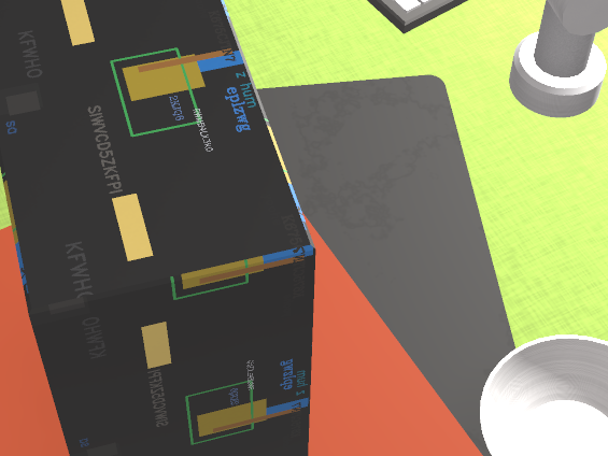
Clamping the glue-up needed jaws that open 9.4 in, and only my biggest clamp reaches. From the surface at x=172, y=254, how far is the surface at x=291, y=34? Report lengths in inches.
Around 34.5 in, point to point.
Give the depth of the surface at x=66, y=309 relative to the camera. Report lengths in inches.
I'd estimate 9.4 in.
